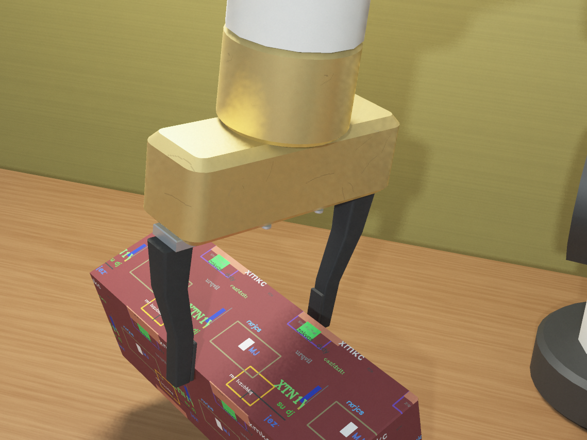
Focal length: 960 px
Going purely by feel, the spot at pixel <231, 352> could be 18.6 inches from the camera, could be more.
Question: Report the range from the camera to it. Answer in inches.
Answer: It's roughly 19.5 inches from the lens.

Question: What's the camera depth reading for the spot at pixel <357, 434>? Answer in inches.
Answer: Estimated at 17.6 inches.

